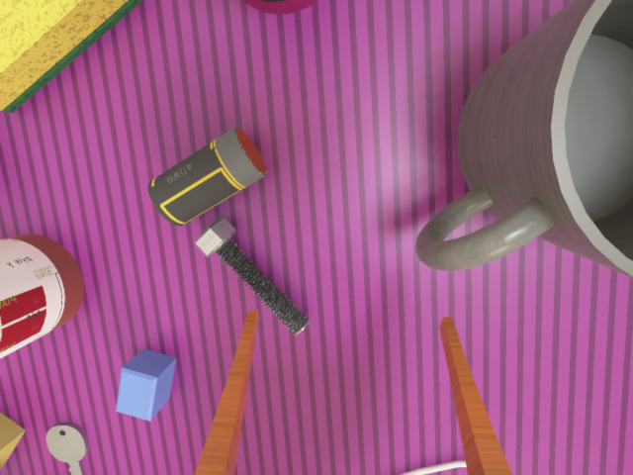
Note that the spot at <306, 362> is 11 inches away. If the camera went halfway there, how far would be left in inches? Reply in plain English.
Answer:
Going by the figure you gave, it's 5.5 inches.
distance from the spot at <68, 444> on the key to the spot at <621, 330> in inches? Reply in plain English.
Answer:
Going straight from the spot at <68, 444> on the key to the spot at <621, 330> covers 15.9 inches.
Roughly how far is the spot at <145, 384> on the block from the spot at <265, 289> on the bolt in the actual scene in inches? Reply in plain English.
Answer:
The 3D distance between the spot at <145, 384> on the block and the spot at <265, 289> on the bolt comes to 4 inches.
